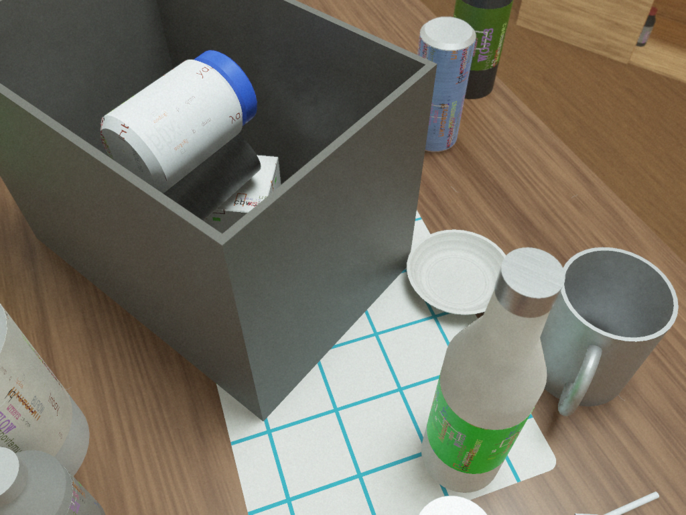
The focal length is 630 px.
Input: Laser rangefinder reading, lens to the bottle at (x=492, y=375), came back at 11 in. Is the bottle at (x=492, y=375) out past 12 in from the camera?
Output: Nope.
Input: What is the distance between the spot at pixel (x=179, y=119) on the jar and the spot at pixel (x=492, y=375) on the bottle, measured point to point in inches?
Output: Straight line: 8 in.
